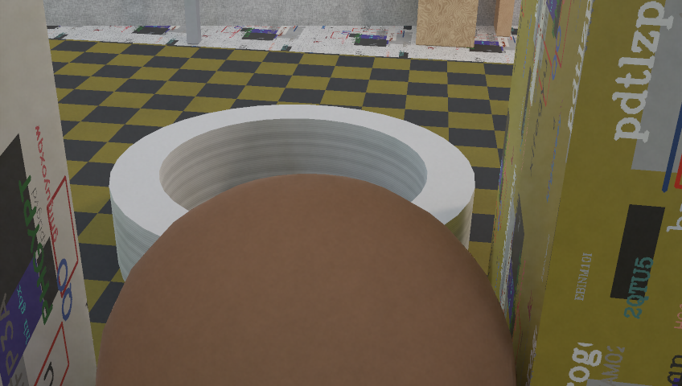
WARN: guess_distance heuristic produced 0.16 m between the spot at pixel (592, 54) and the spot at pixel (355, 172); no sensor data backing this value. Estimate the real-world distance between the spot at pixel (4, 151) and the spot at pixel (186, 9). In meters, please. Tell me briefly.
roughly 2.55 m
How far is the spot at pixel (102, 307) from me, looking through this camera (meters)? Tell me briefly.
It's 0.202 m away.
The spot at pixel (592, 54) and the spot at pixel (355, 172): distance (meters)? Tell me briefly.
I'd say 0.171 m.
